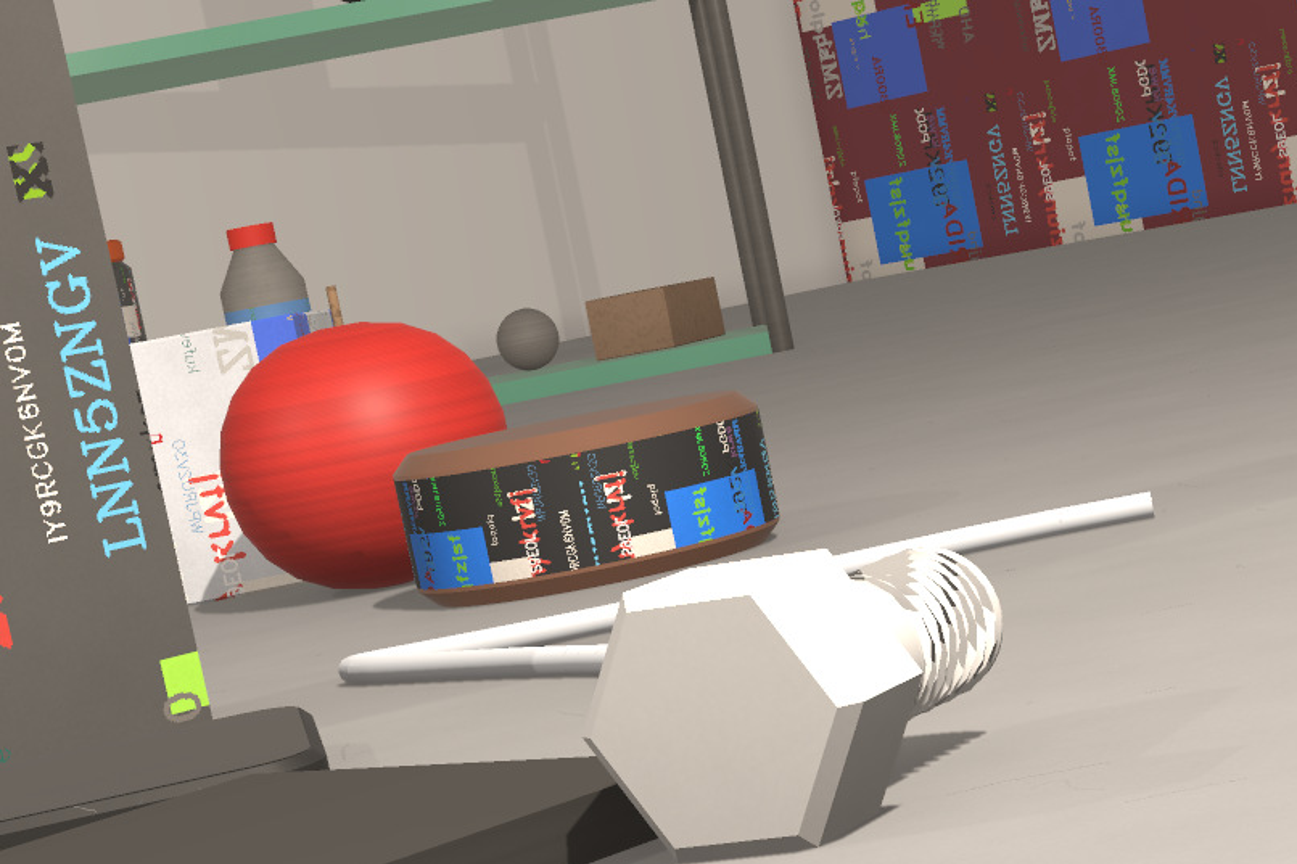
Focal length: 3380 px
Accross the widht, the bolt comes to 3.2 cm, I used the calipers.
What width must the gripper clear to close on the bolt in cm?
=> 3.2
